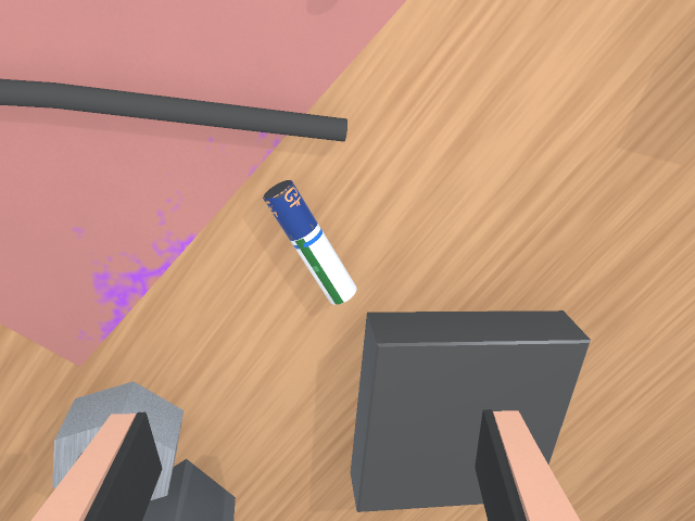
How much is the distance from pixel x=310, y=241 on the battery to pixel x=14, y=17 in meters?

0.098 meters

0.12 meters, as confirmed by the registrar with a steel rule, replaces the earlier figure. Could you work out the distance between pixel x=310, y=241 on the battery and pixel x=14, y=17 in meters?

0.12 meters

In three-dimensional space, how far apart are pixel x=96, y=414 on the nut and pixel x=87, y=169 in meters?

0.103 meters

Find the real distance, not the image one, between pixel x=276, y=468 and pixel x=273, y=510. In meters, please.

0.032 meters

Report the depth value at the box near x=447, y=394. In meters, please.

0.226 meters

